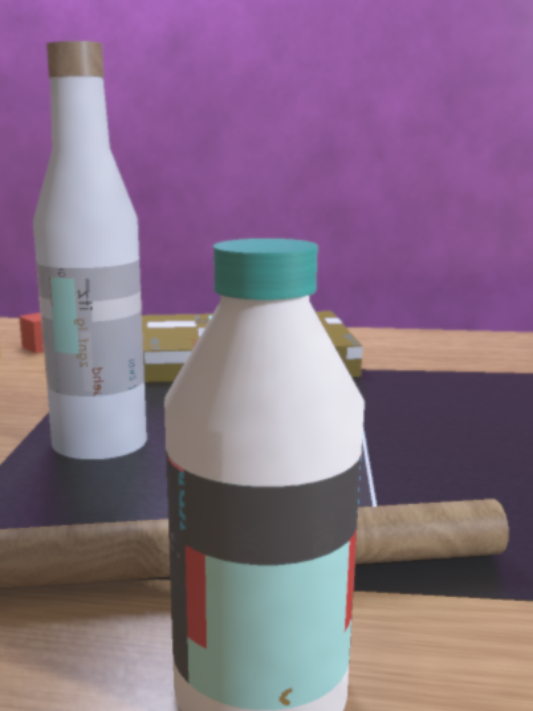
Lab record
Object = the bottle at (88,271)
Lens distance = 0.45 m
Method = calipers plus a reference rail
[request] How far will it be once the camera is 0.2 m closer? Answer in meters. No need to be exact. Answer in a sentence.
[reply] It works out to 0.25 m.
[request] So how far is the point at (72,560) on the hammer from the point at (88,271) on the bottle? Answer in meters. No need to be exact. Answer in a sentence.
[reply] A string stretched from the point at (72,560) on the hammer to the point at (88,271) on the bottle would measure 0.19 m.
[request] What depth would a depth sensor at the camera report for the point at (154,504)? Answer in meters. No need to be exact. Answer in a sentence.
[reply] The camera depth at the point at (154,504) is 0.42 m.
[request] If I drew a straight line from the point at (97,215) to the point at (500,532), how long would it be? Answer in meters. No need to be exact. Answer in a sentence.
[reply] The vector from the point at (97,215) to the point at (500,532) has a length of 0.28 m.
